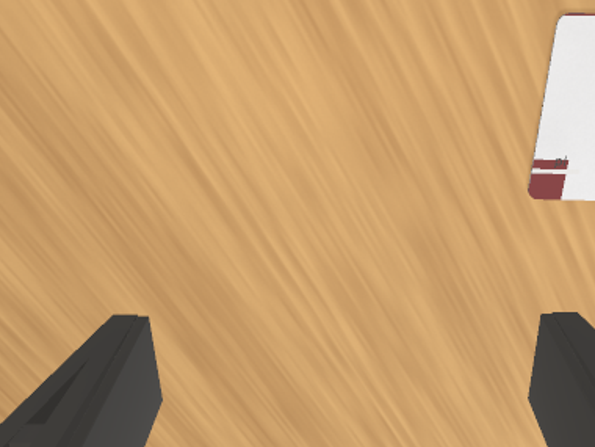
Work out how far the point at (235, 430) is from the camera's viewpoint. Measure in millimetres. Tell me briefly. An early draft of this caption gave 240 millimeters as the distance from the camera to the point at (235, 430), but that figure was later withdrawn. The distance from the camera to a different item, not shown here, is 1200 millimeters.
The camera sees the point at (235, 430) at a depth of 236 millimeters.
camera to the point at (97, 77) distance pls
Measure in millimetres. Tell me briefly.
Measured from the camera, the point at (97, 77) is 180 millimeters away.
